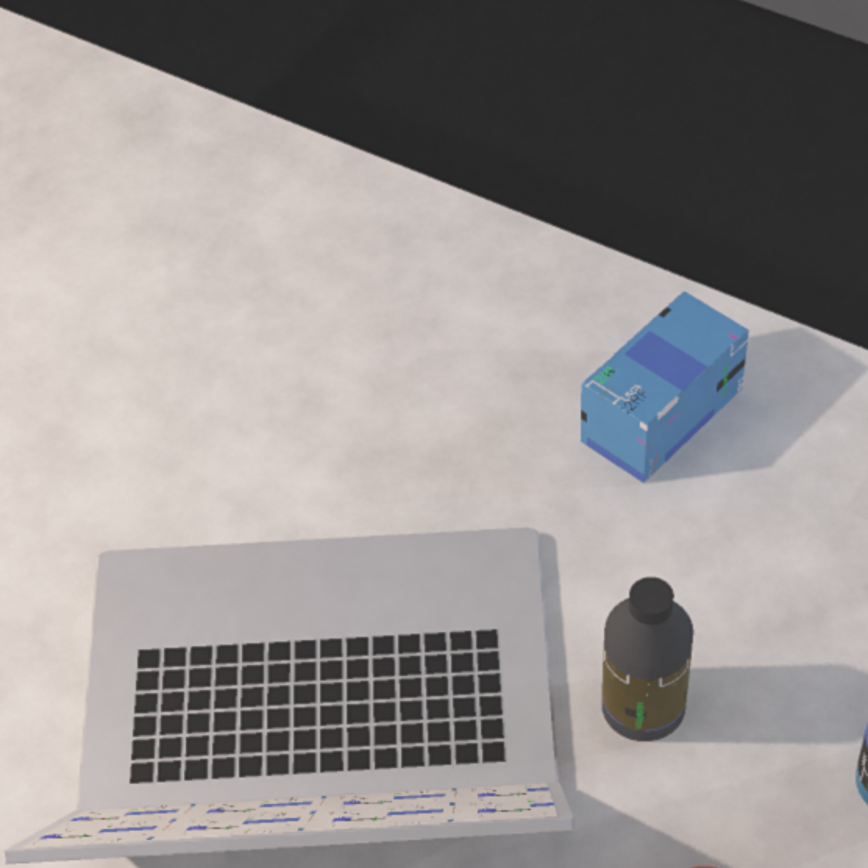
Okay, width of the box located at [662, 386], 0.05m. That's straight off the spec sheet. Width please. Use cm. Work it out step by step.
Actual size = 5.0 cm (your figure)
No estimate is needed, so the answer is 5.0 cm.
